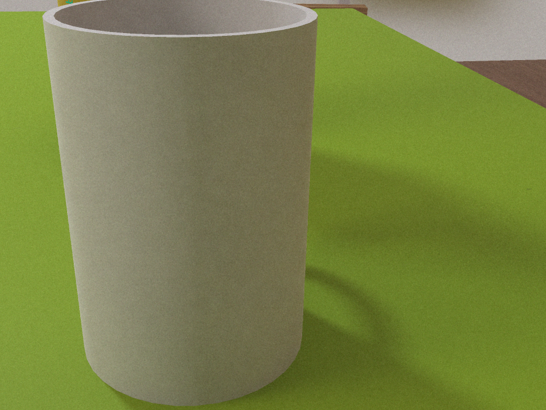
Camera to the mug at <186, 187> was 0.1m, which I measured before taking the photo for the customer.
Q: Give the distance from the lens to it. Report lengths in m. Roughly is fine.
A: 0.1m.
